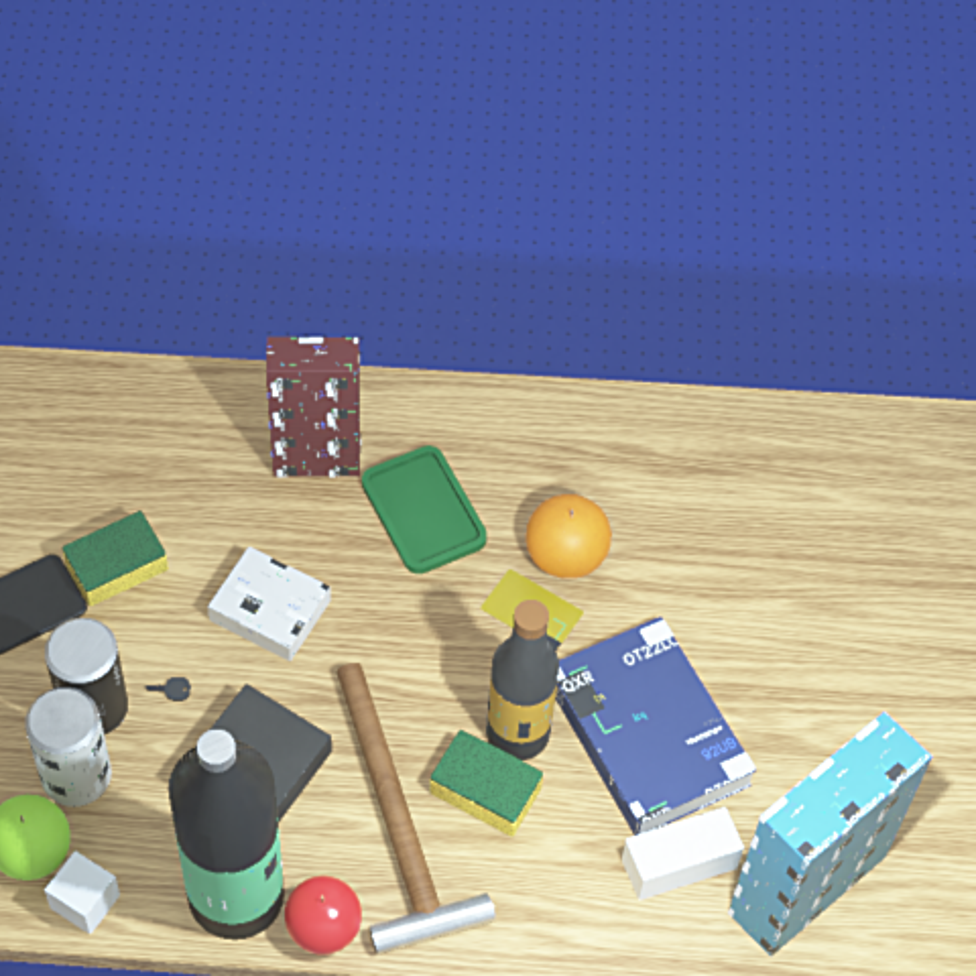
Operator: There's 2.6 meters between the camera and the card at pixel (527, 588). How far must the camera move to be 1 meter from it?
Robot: That comes to 1.6 meters.
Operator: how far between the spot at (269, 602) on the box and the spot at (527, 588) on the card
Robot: Straight line: 0.3 meters.
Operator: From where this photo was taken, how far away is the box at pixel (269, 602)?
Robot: Depth: 2.6 meters.
